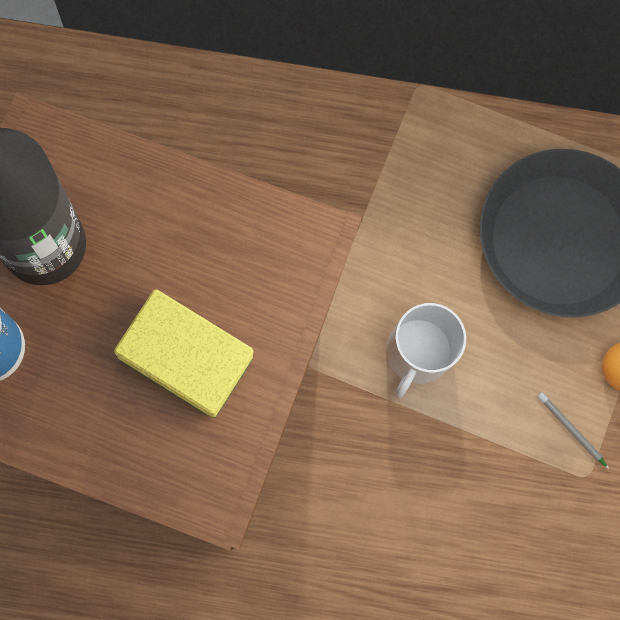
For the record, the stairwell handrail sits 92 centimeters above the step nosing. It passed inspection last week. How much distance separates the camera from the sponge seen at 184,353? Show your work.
Real size ≈ 6.6 cm
Endpoints: (163, 386), (205, 319)
Apparent size = √((205 − 163)² + (386 − 319)²) = 79 px
Focal length ≈ 1130 px
Depth = focal length × real size ÷ apparent size = 1130 × 6.6 ÷ 79 = 94.4 cm
